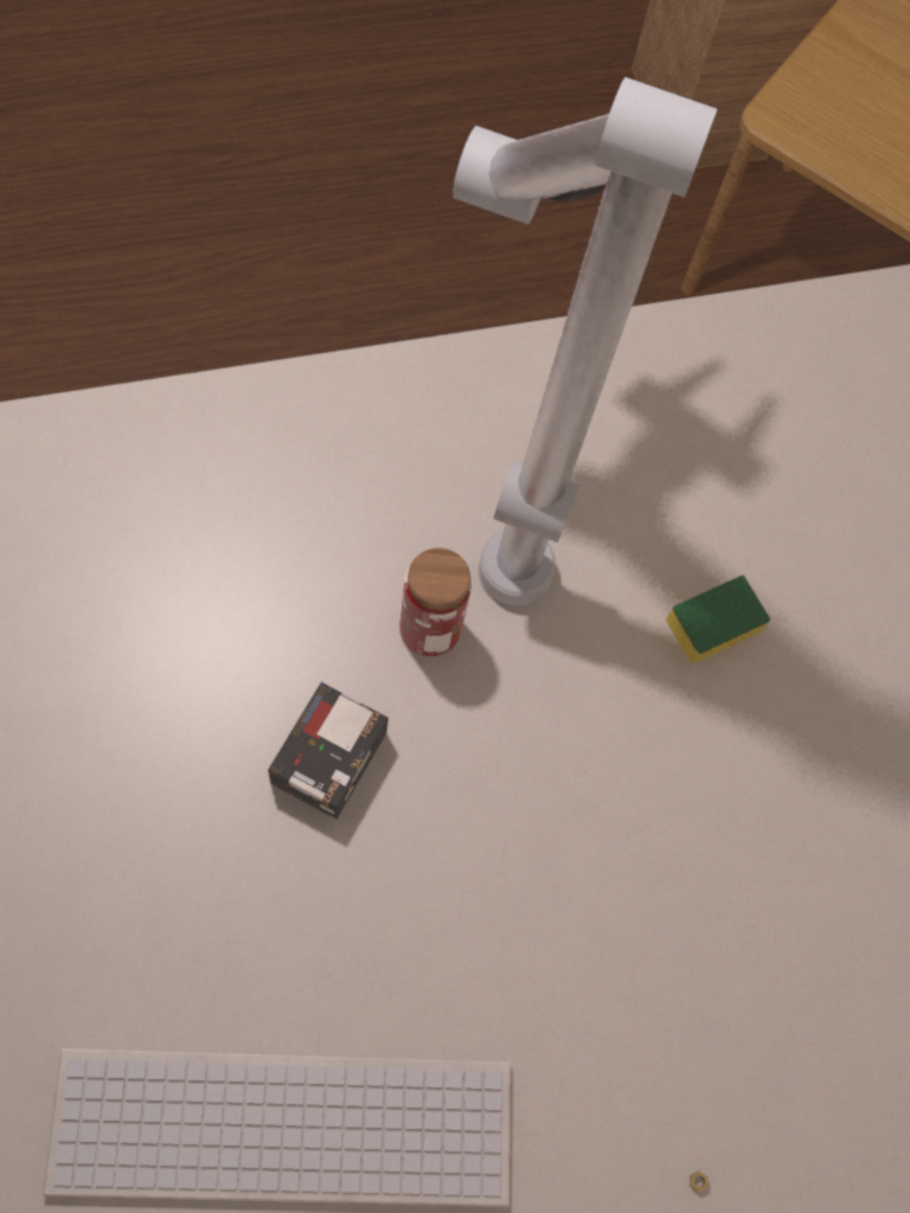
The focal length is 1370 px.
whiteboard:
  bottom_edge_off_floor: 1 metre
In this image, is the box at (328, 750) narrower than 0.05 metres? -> No
